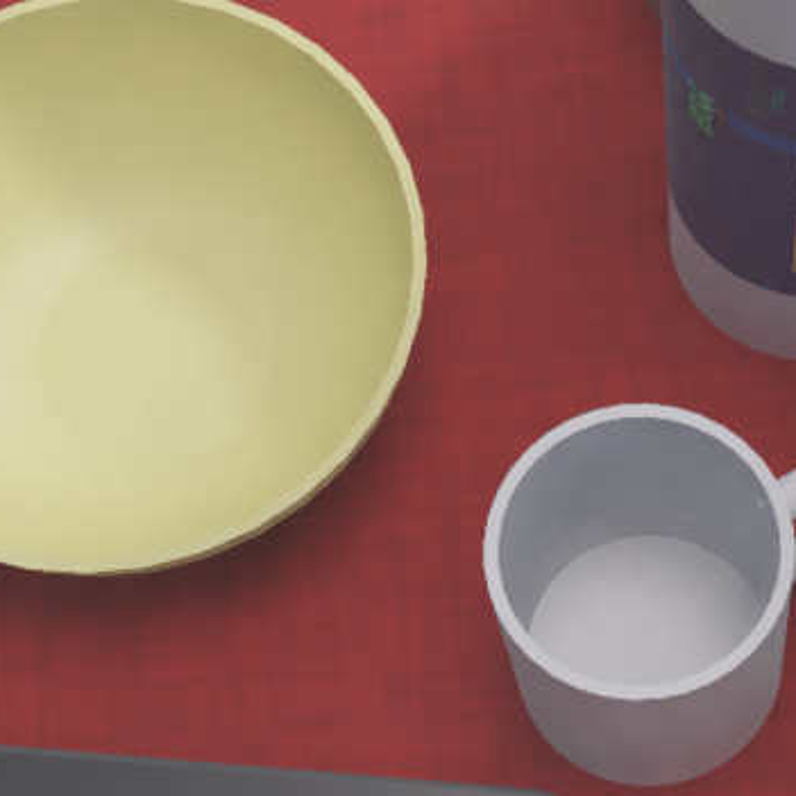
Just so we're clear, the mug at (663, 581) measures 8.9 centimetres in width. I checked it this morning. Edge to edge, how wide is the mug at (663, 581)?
8.9 centimetres
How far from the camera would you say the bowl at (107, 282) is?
77.2 centimetres
